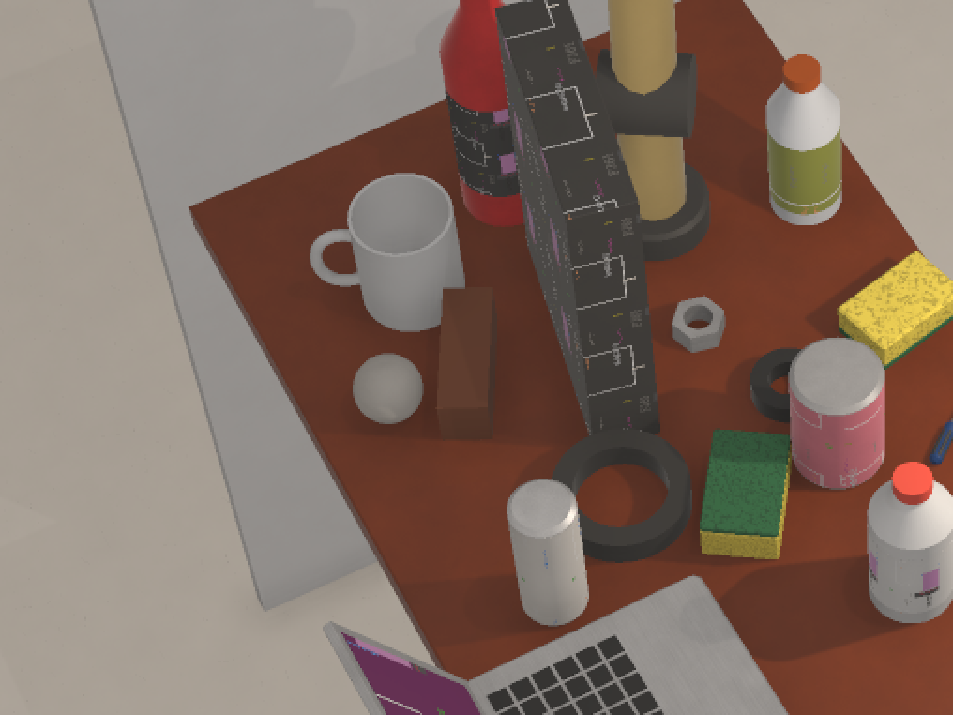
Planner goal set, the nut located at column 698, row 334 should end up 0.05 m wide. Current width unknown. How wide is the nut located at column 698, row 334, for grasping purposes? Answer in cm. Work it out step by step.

Distance from the camera ≈ 281.8 cm
Opposite edges: (672, 330), (723, 318)
Apparent size = √((723 - 672)² + (330 - 318)²) = 52 px
Focal length ≈ 3460 px
Actual size = distance from the camera × apparent size / focal length = 281.8 × 52 / 3460 = 4.2 cm
